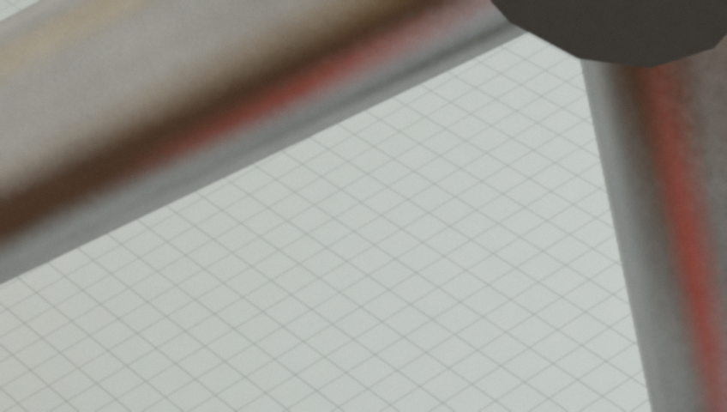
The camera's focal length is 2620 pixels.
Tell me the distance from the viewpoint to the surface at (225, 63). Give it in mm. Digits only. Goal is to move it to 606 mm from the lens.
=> 782
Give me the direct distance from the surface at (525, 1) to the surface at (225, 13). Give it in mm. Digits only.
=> 91
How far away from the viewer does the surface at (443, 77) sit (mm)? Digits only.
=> 1347
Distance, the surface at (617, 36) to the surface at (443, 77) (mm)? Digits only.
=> 602
